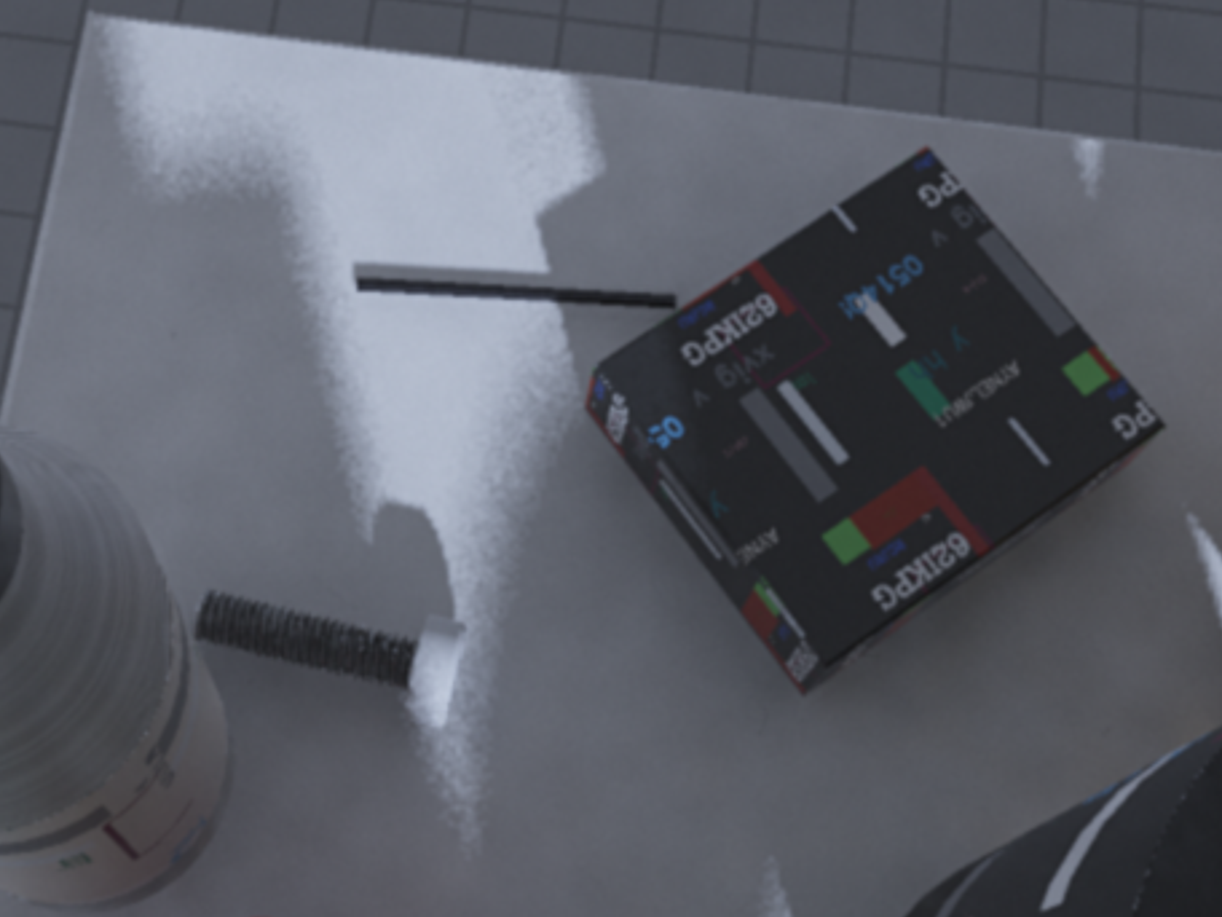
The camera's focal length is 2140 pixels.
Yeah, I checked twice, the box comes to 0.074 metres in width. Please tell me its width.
0.074 metres
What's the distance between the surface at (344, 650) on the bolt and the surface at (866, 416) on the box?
Around 0.094 metres
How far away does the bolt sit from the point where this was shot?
Around 0.352 metres
